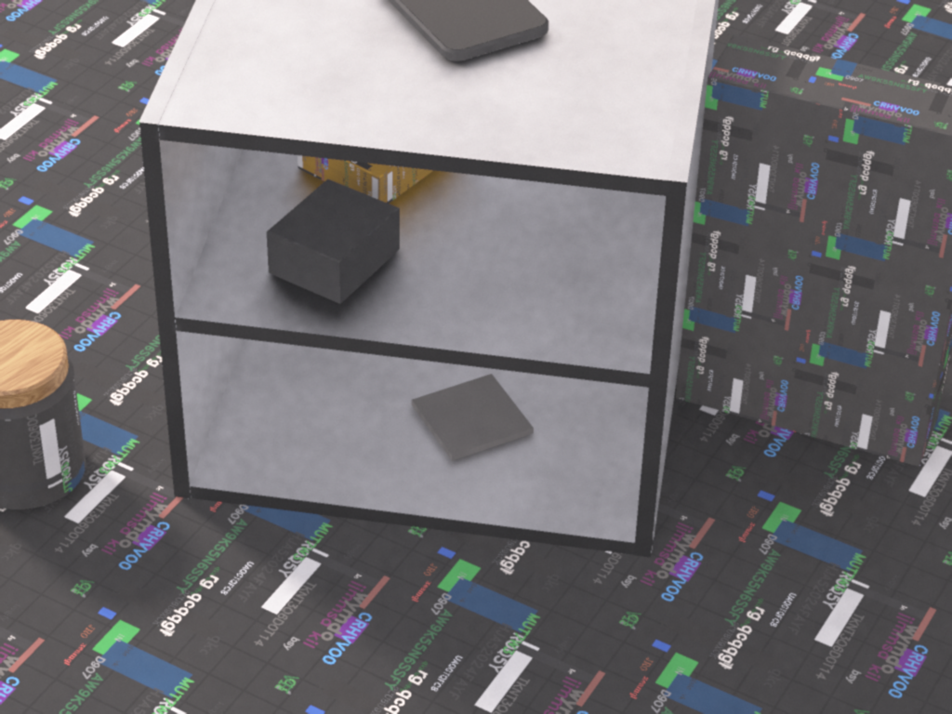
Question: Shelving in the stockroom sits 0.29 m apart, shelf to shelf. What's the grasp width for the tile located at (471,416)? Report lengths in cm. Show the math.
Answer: Distance ≈ 159.9 cm
Edge pixels: (431, 430), (513, 402)
Span in the image = √((513 - 431)² + (430 - 402)²) = 87 px
Focal length ≈ 2320 px
Physical span = distance · span in the image / focal length = 159.9 · 87 / 2320 = 6.0 cm
